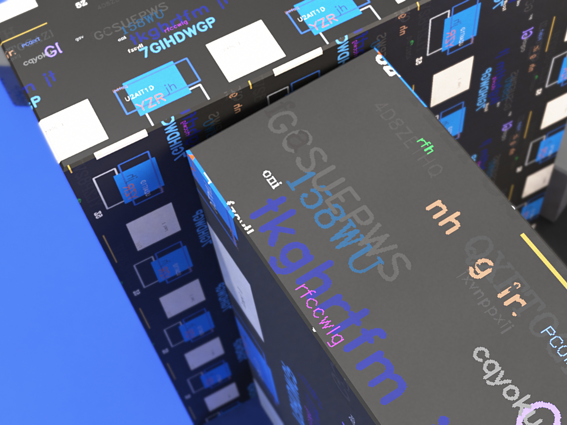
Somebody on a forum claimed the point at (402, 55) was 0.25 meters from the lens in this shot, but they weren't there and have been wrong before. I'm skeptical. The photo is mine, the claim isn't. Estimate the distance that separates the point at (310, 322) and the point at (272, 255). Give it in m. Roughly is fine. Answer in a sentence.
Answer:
It's about 0.02 meters.
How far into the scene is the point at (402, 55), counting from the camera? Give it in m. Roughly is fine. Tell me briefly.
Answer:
0.28 meters, roughly.
